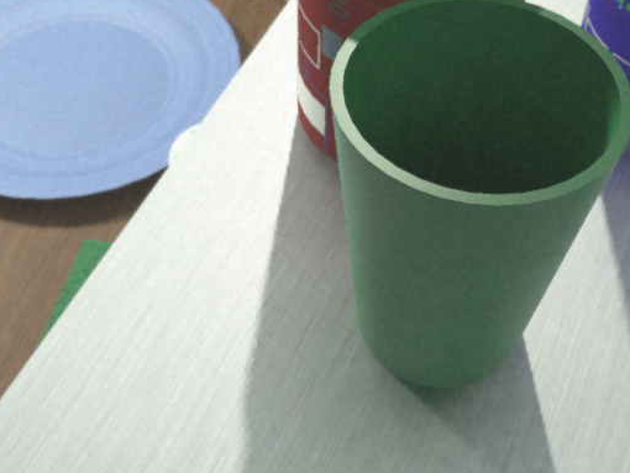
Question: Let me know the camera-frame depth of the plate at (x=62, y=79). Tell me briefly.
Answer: Roughly 795 millimetres from the viewpoint.

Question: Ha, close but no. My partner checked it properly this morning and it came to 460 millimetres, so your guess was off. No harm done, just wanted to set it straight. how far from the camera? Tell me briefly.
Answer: 460 millimetres.

